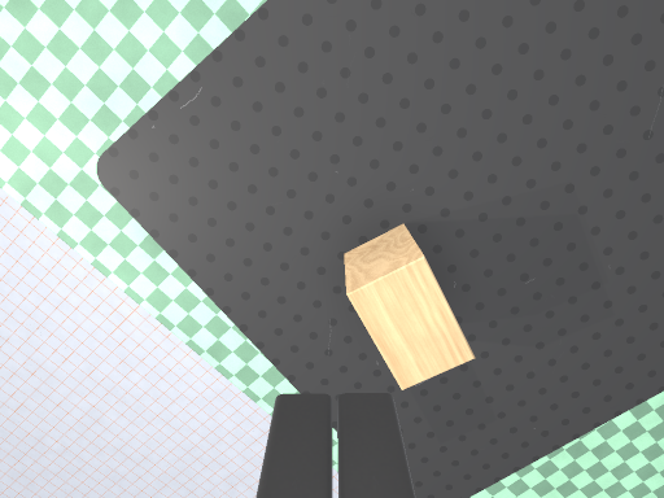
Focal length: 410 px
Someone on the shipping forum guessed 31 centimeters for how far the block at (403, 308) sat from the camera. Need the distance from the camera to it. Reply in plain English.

Roughly 23.8 centimeters from the viewpoint.

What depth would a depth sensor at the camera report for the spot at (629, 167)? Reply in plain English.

Estimated at 28.7 centimeters.

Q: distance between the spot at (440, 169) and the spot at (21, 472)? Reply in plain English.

Roughly 204.1 centimeters in a straight line.

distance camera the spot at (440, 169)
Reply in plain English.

It's about 28.8 centimeters away.

